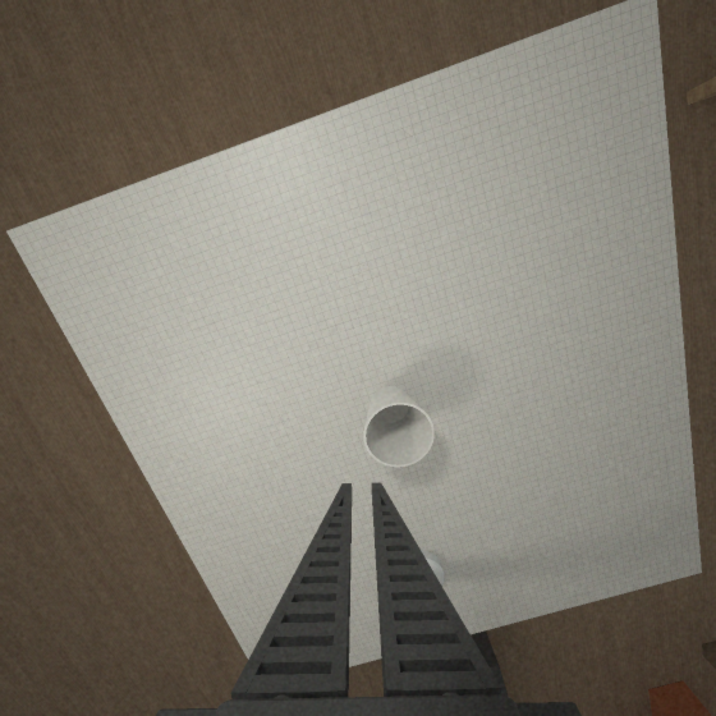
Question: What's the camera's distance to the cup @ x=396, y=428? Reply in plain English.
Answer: About 502 millimetres.

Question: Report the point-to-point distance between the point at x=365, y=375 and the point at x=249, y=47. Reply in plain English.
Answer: I get 1235 millimetres.

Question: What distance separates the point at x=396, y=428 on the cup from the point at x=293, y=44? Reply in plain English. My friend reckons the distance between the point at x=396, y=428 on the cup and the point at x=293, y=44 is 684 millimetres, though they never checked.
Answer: Estimated: 1291 millimetres.

